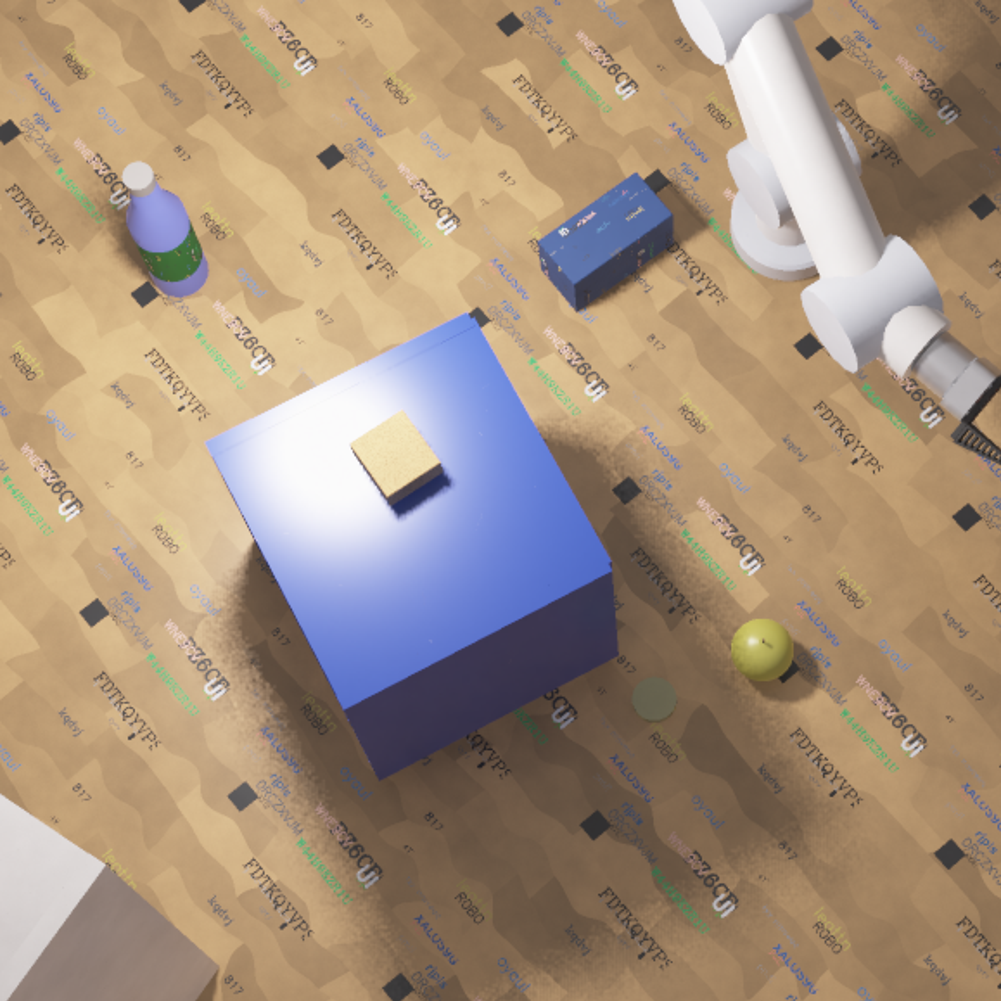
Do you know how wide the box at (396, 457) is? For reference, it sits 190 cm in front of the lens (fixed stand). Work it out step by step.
Depth = 190.0 cm (your figure)
Endpoints: (368, 476), (423, 439)
Span in pixels = √((423 − 368)² + (476 − 439)²) = 66 px
Focal length ≈ 2600 px
Actual span = depth × span in pixels / focal length = 190.0 × 66 / 2600 = 4.8 cm
